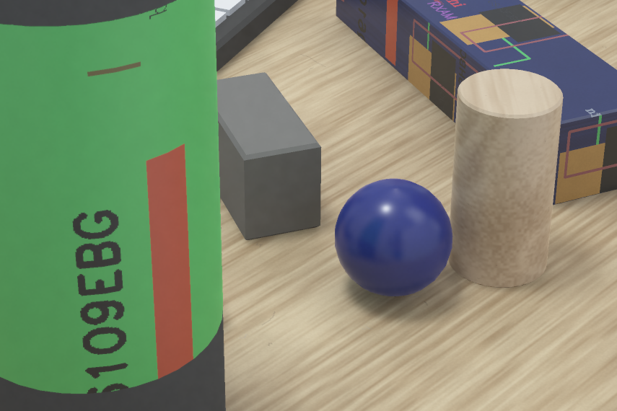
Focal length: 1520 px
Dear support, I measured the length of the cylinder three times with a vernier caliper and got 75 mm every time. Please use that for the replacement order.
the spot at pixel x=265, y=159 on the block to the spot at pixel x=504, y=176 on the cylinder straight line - 86 mm
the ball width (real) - 39 mm
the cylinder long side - 75 mm
